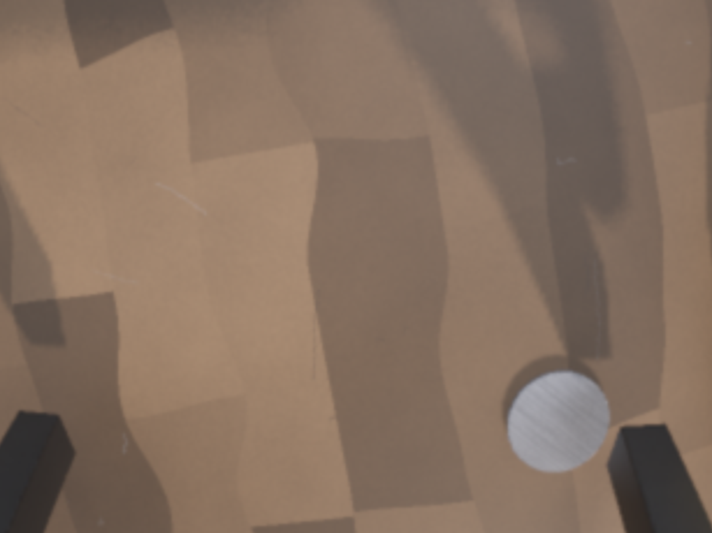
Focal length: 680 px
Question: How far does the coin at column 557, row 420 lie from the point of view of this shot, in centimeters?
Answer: 12 centimeters

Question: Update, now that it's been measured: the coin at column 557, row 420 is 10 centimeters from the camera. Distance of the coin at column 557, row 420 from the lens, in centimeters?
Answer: 10 centimeters

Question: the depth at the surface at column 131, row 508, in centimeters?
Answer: 11 centimeters

